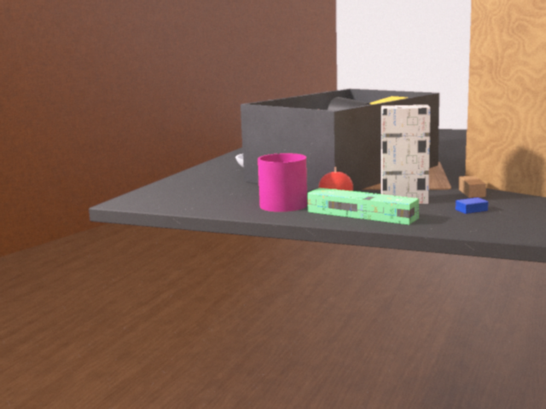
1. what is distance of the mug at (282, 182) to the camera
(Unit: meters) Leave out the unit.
1.31
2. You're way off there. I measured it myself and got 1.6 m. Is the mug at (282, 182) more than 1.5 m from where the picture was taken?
yes
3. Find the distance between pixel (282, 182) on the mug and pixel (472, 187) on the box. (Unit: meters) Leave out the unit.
0.45
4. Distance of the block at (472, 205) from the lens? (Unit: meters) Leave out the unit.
1.54
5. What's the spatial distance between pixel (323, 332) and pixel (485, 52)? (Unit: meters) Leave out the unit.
2.21
